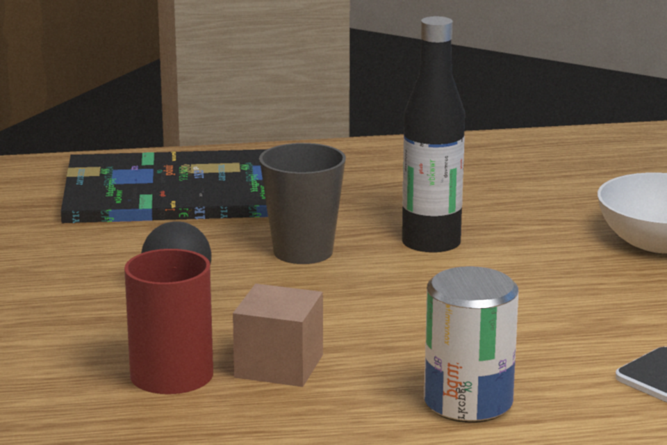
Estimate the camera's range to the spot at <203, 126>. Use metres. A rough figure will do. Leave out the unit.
2.9
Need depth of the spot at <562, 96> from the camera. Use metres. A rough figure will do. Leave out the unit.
5
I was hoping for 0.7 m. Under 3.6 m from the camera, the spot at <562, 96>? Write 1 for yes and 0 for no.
0
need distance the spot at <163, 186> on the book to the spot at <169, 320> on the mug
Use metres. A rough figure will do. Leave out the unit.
0.4
